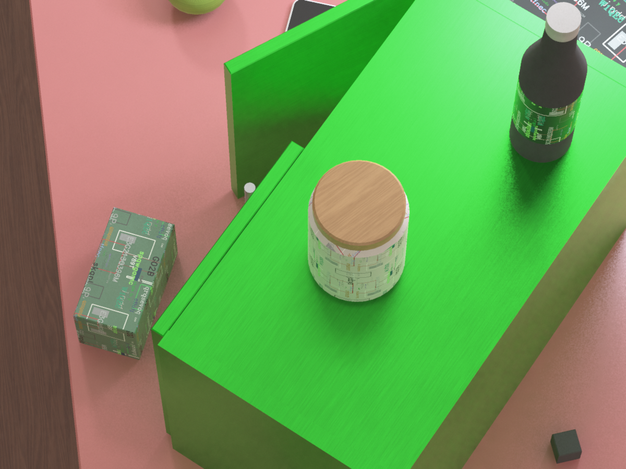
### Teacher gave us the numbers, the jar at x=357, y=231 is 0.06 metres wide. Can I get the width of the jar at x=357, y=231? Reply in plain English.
Using the given value, 0.06 metres.

